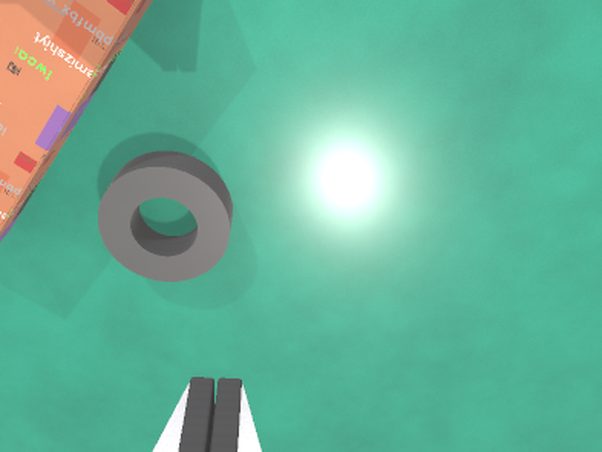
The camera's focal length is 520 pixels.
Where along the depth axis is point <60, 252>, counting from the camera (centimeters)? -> 26.8
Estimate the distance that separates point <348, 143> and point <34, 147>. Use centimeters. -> 13.7
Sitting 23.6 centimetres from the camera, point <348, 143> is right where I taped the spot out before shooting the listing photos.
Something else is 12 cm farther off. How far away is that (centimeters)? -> 35.6
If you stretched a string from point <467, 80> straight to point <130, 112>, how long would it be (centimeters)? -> 14.4
